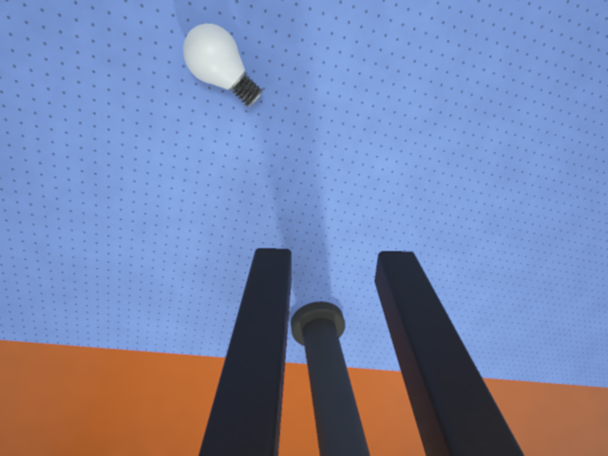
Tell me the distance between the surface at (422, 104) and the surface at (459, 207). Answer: Approximately 16.6 centimetres
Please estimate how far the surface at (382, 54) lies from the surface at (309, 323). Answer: Approximately 38.8 centimetres
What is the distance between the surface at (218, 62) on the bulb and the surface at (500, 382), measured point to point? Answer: Approximately 244.1 centimetres
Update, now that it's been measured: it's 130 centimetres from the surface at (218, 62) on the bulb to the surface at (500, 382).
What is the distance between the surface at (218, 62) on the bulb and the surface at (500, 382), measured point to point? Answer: 130 centimetres
